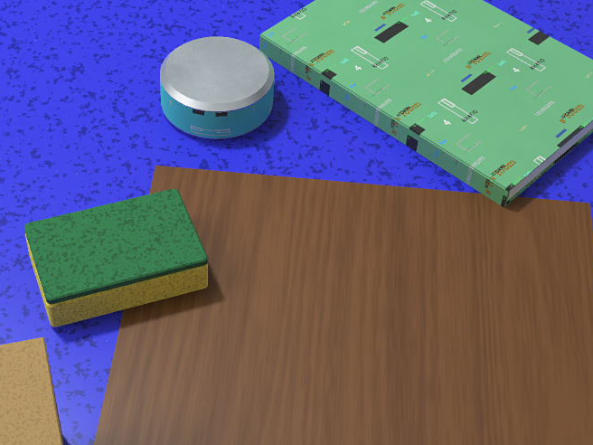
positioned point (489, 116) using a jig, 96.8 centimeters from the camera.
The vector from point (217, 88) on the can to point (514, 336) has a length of 31.6 centimeters.
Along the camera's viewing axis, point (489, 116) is 96.8 centimeters out.
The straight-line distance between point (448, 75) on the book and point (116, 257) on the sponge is 35.4 centimeters.
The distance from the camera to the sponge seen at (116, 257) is 82 centimeters.
